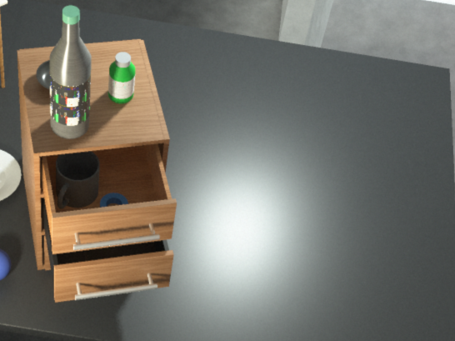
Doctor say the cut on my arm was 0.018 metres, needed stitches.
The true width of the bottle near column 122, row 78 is 0.05 metres.
